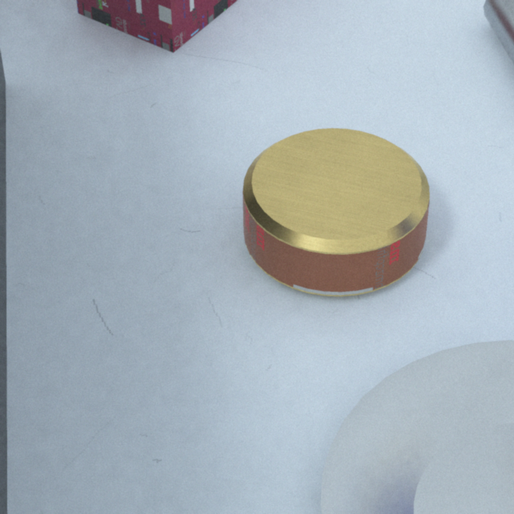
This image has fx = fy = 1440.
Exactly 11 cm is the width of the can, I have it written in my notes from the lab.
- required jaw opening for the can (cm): 11
